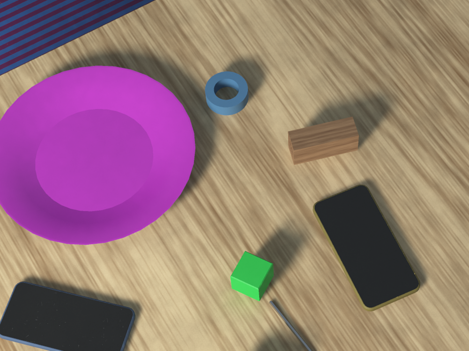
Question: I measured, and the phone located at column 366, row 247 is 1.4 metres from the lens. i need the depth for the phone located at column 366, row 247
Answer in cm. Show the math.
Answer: Depth = 140.0 cm, as given
No estimate is needed, so the answer is 140.0 cm.
